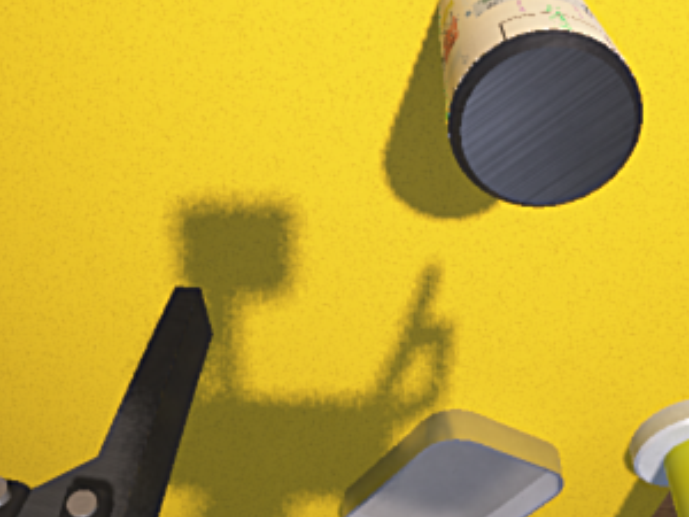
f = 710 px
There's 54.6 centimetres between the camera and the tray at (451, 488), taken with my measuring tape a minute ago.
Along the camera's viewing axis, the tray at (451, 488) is 54.6 centimetres out.
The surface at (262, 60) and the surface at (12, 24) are 14.1 centimetres apart.
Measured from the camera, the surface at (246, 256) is 41.9 centimetres away.
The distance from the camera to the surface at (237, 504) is 59.1 centimetres.
